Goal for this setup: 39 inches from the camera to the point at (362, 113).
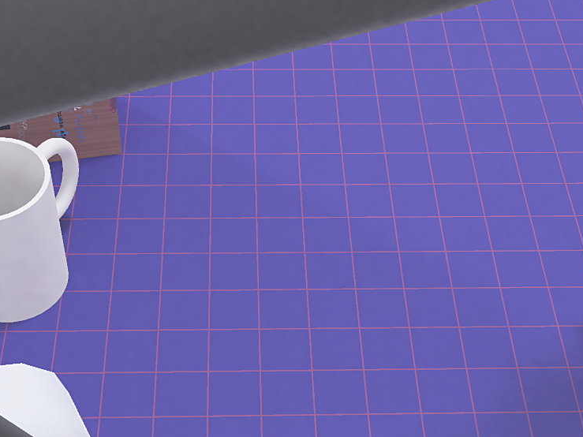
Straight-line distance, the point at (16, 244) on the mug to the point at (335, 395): 8.1 inches.
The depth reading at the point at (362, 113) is 32.3 inches.
